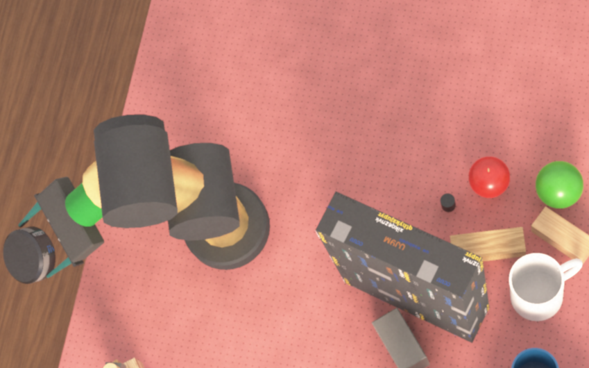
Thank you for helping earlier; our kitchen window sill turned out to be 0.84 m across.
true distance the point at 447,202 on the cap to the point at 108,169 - 0.5 m
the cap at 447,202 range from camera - 2 m
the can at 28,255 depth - 2 m
